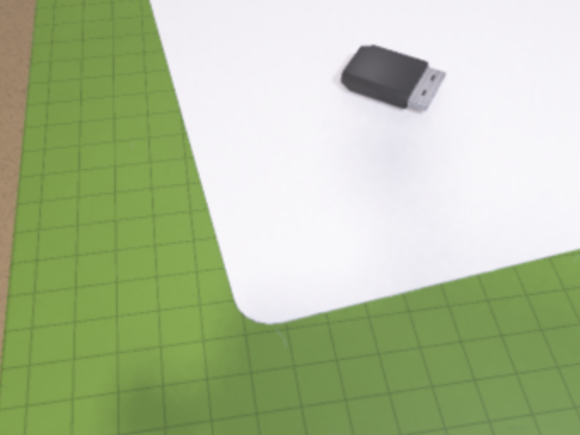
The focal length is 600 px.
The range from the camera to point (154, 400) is 19.8 centimetres.
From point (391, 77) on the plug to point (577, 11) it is 12.5 centimetres.
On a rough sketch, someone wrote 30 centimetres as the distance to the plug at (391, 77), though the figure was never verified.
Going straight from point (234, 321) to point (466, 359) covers 8.4 centimetres.
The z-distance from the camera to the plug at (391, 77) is 29 centimetres.
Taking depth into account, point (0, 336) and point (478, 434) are 94.8 centimetres apart.
